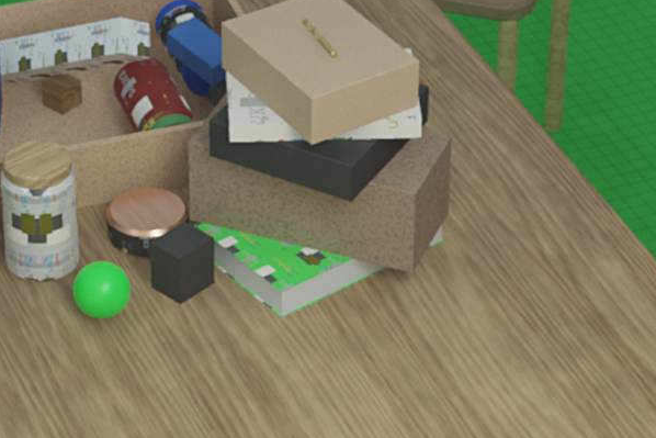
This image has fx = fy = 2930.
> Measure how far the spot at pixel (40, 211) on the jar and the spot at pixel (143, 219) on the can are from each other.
0.13 meters.
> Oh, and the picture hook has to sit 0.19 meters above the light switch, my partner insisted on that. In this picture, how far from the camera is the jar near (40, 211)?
2.93 meters.
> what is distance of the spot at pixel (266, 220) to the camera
2.99 meters.
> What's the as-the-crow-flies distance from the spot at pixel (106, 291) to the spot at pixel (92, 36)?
0.37 meters.
